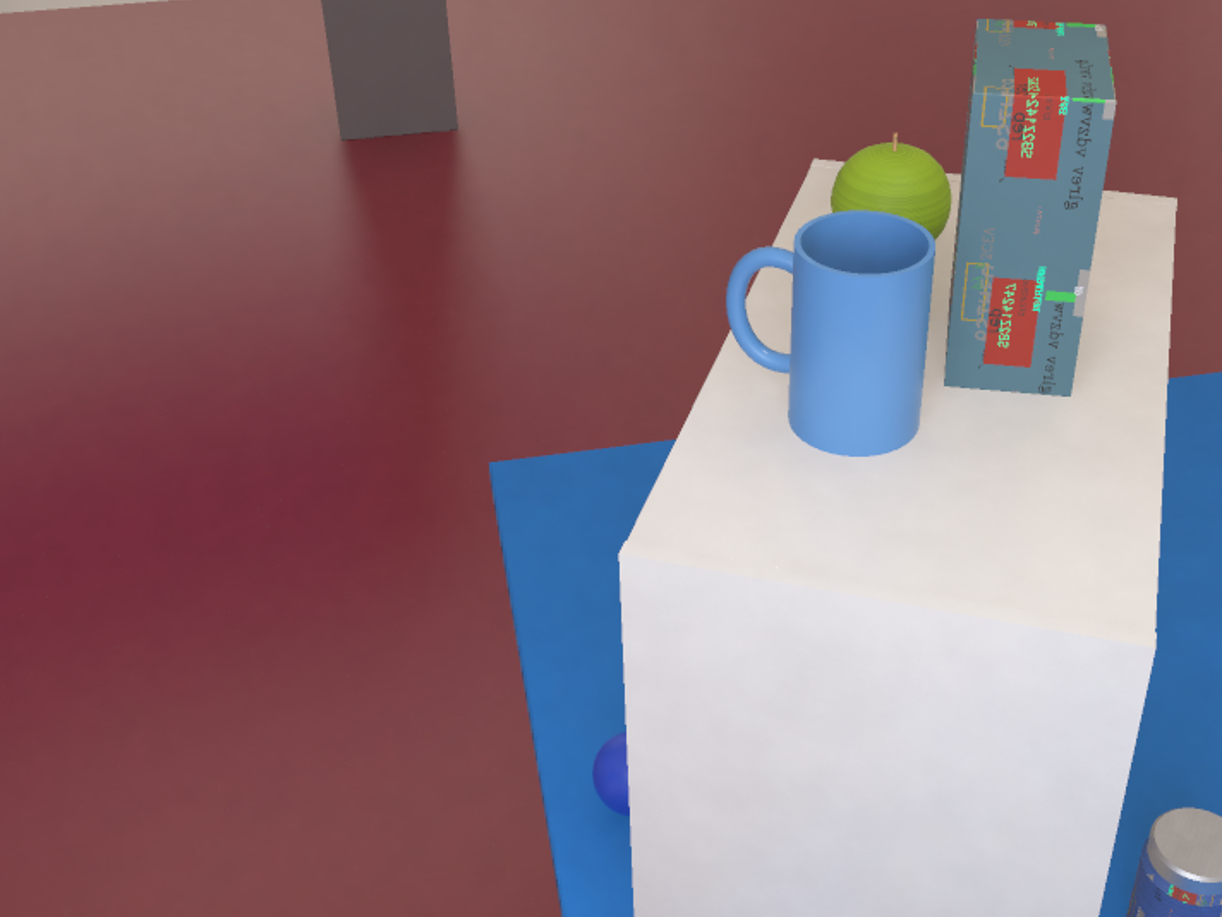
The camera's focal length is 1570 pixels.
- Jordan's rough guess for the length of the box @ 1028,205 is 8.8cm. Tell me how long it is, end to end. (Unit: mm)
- 186mm
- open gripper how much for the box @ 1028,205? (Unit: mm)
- 65mm
